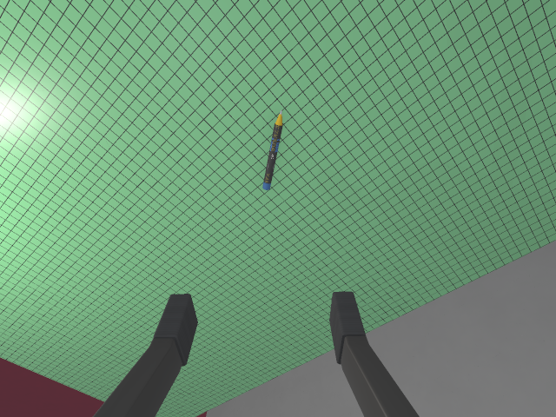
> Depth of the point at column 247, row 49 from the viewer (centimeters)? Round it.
About 30 cm
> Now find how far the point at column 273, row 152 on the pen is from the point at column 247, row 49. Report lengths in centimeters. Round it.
About 11 cm
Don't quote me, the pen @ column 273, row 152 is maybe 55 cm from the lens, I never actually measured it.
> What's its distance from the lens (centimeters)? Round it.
About 35 cm
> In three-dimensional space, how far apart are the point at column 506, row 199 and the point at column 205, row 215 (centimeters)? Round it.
About 43 cm
